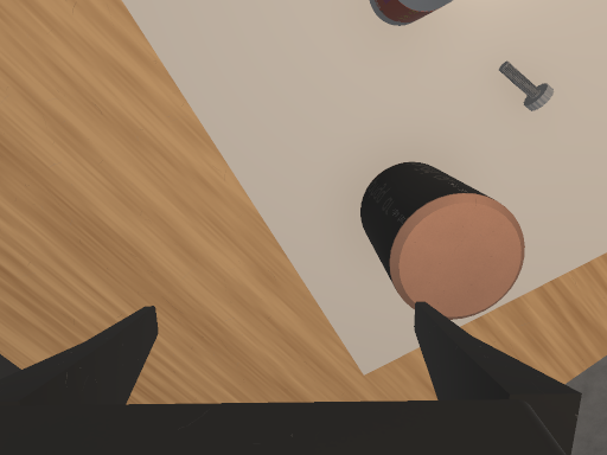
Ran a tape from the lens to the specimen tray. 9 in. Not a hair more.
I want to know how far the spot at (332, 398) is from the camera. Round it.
Around 15 in.
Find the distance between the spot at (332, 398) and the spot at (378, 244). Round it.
Around 8 in.
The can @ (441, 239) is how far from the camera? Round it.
Around 9 in.
